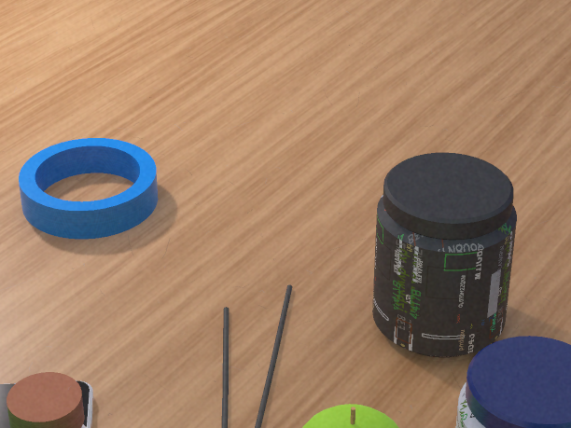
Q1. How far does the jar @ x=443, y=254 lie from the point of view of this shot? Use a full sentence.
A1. The camera depth at the jar @ x=443, y=254 is 791 mm.

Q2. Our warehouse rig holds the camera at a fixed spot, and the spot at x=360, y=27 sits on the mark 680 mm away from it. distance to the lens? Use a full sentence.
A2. In camera coordinates, the spot at x=360, y=27 has a depth of 680 mm.

